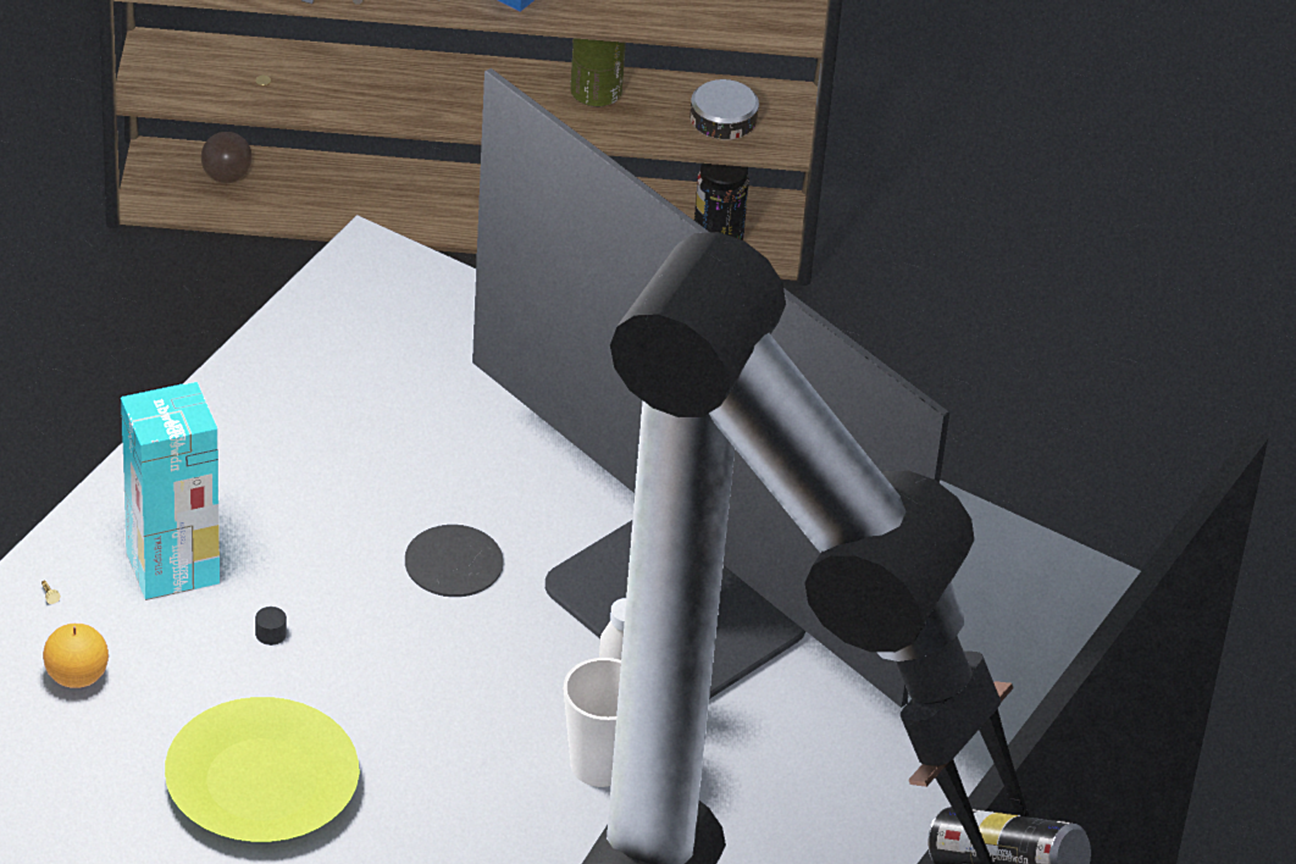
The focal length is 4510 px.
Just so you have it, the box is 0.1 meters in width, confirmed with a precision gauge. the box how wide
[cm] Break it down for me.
Real size ≈ 10.0 cm, as given
No estimate is needed, so the answer is 10.0 cm.
